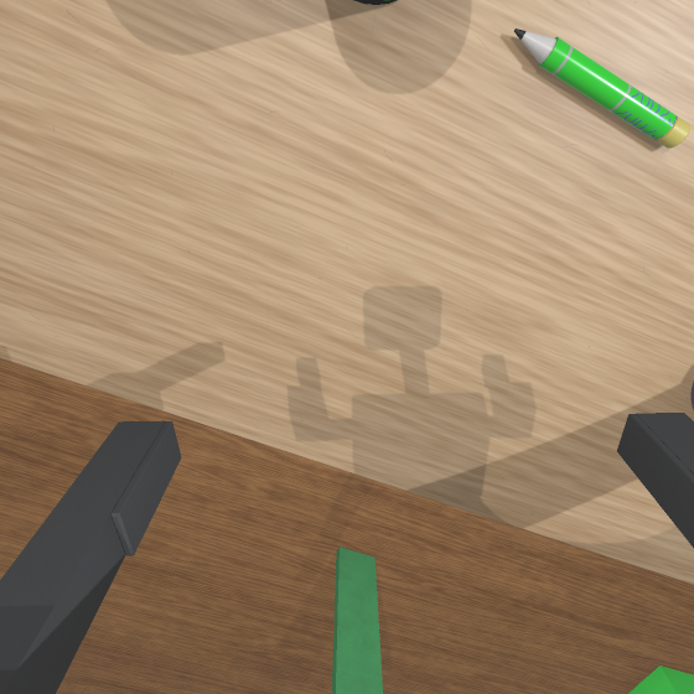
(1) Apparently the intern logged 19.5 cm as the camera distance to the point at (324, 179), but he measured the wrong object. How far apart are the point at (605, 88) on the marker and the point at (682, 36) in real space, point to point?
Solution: About 4.9 cm
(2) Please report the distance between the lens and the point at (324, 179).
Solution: About 26 cm
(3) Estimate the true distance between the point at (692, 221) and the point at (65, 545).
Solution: About 33.6 cm
